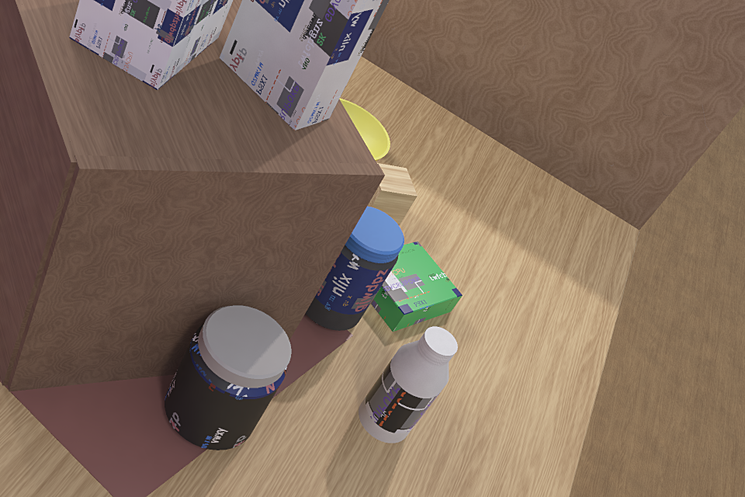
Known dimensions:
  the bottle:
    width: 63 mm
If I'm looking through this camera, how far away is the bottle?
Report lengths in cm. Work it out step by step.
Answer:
True size ≈ 6.3 cm (as stated)
Edge pixels: (386, 366), (433, 401)
Size in pixels = √((433 − 386)² + (401 − 366)²) = 59 px
Focal length ≈ 1000 px
Depth = focal length × true size / size in pixels = 1000 × 6.3 / 59 = 106.8 cm
